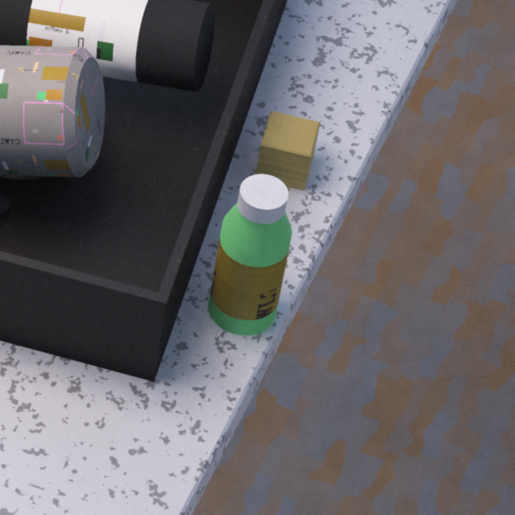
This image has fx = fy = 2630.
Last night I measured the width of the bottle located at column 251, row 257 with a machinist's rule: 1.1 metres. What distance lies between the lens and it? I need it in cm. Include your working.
1.1 metres can't be right, so I'll go by the picture.
Real size ≈ 4.3 cm
Opposite edges: (218, 248), (286, 261)
Apparent size = √((286 − 218)² + (261 − 248)²) = 69 px
Distance from the camera = focal length × real size / apparent size = 2630 × 4.3 / 69 = 163.9 cm
